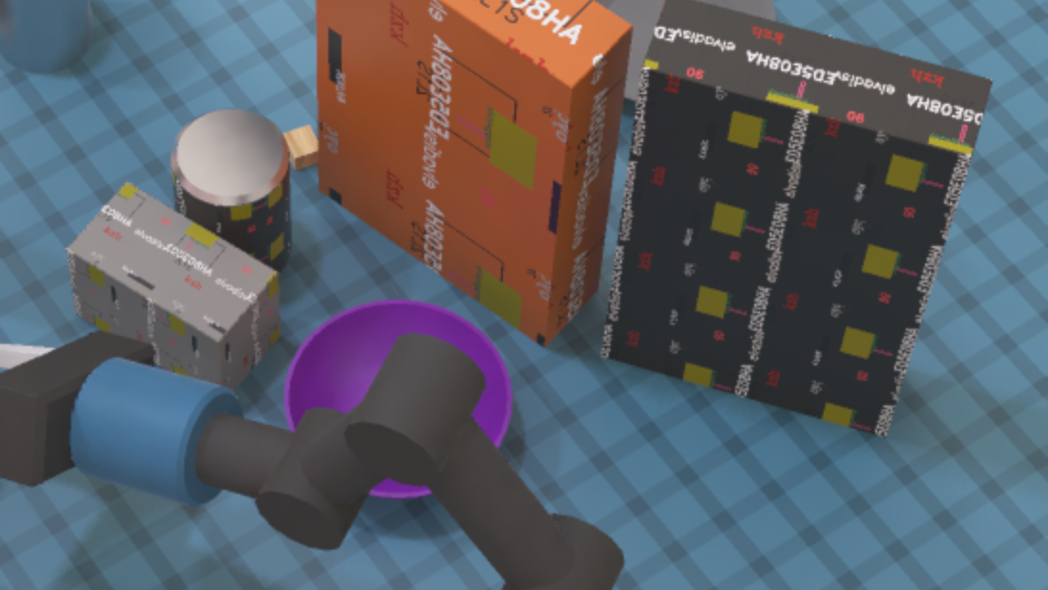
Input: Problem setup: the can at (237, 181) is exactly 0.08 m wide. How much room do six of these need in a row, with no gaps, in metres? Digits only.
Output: 0.48
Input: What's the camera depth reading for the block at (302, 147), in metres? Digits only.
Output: 2.26
